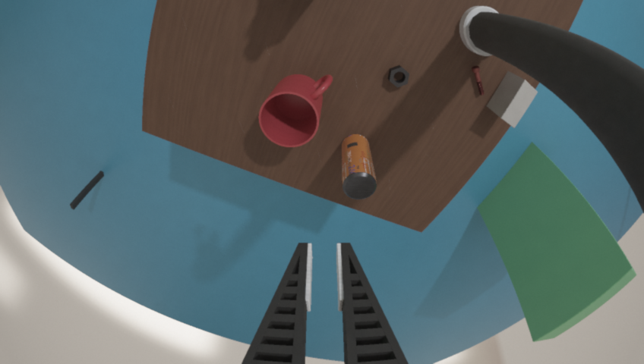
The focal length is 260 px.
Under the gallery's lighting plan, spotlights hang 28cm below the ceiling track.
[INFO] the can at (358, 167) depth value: 39cm
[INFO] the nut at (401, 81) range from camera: 40.5cm
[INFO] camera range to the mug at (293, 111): 45.8cm
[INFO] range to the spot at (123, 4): 82.7cm
